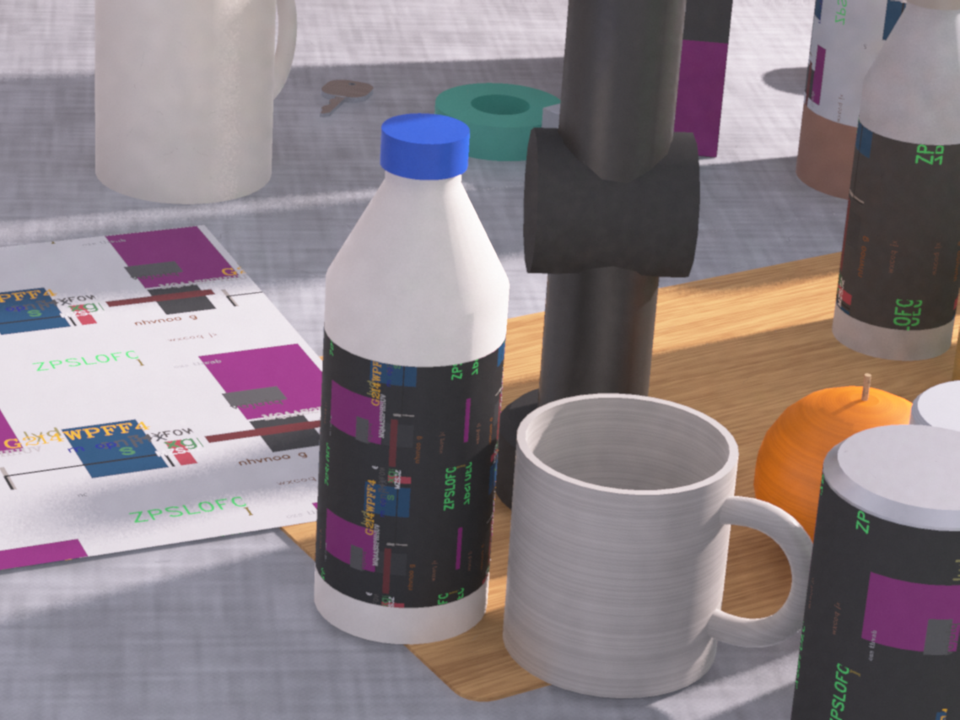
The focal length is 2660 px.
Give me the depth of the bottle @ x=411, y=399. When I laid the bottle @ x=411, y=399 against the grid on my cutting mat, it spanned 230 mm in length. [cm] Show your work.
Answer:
Real span = 23.0 cm (from the question)
Opposite edges: (401, 644), (424, 113)
Span in the image = sqrt((424 - 401)^2 + (644 - 113)^2) = 531 px
Distance from the camera = focal length * real span / span in the image = 2660 * 23.0 / 531 = 115.2 cm
